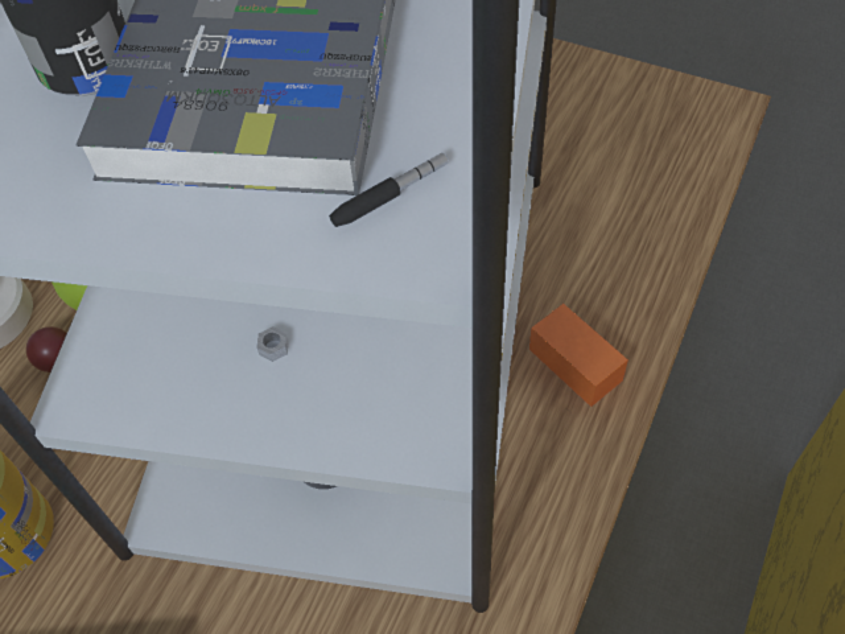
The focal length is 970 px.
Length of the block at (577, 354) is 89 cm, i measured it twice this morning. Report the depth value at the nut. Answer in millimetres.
approx. 663 mm
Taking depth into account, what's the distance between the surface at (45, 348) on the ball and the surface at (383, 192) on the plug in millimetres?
approx. 551 mm
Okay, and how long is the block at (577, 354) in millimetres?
89 cm can't be right. It looks like about 89 mm.
